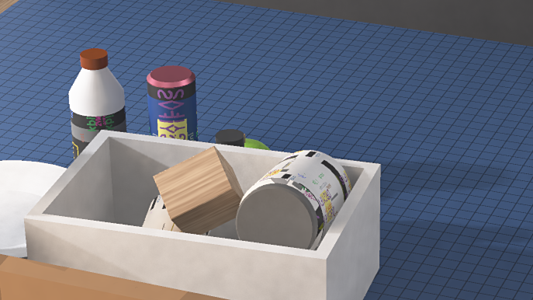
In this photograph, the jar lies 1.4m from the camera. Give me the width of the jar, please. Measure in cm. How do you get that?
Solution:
Distance = 140.0 cm (from the question)
Opposite edges: (257, 182), (331, 225)
Apparent span = sqrt((331 - 257)^2 + (225 - 182)^2) = 86 px
Focal length: about 1900 px
True span = distance * apparent span / focal length = 140.0 * 86 / 1900 = 6.3 cm
